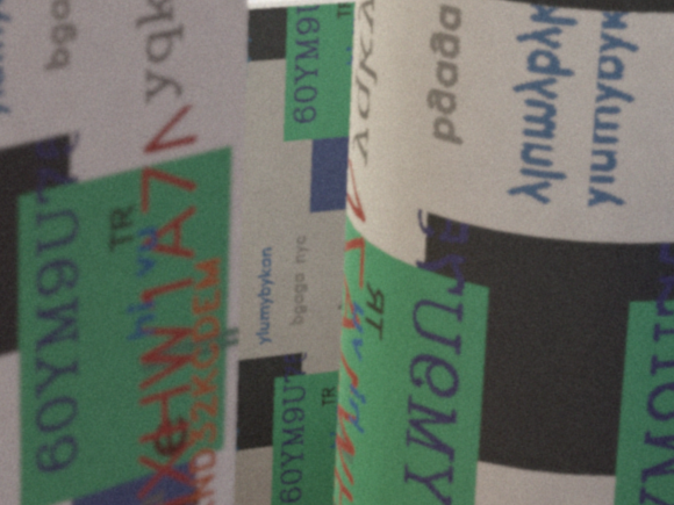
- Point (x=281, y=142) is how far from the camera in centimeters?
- Along the camera's viewing axis, point (x=281, y=142) is 51.6 centimeters out.
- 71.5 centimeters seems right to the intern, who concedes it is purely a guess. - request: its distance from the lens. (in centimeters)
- Measured from the camera, point (x=281, y=142) is 51.6 centimeters away.
